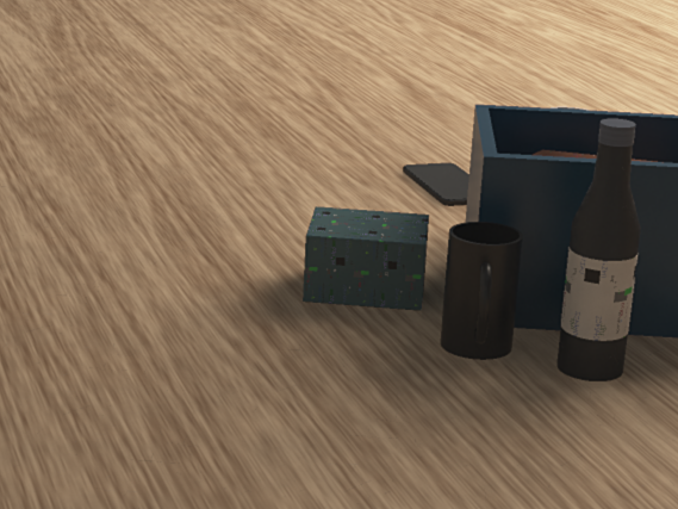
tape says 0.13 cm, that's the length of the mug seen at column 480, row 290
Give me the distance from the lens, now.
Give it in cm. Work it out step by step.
0.13 cm can't be right, so I'll go by the picture.
True size ≈ 12.8 cm
Edges: (474, 358), (486, 222)
Apparent size = √((486 − 474)² + (358 − 222)²) = 137 px
Focal length ≈ 1580 px
Depth = focal length × true size / apparent size = 1580 × 12.8 / 137 = 147.6 cm
